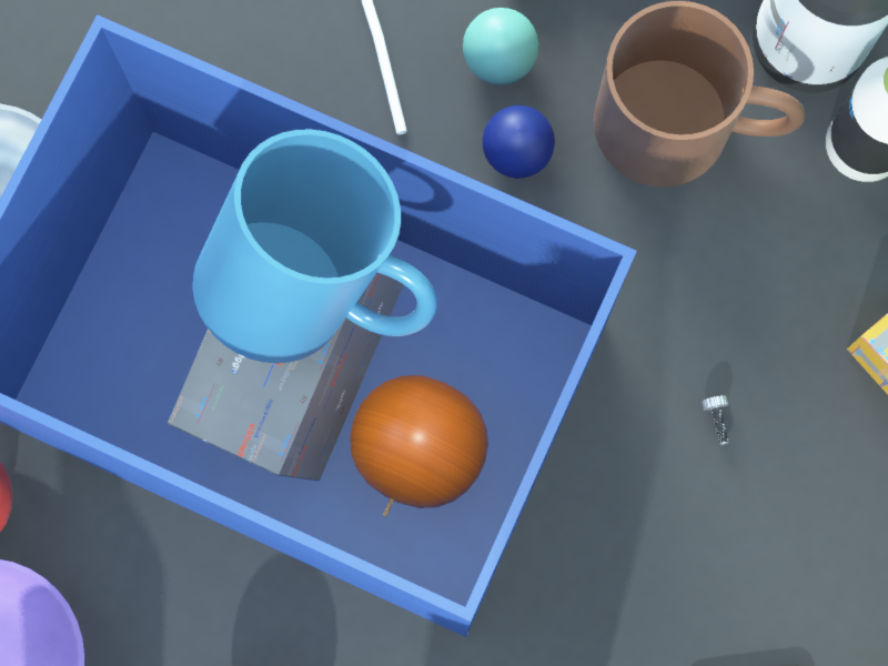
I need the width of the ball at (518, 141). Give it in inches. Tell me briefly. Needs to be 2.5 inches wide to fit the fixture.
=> 1.6 inches
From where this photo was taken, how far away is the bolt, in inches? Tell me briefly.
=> About 40.8 inches.
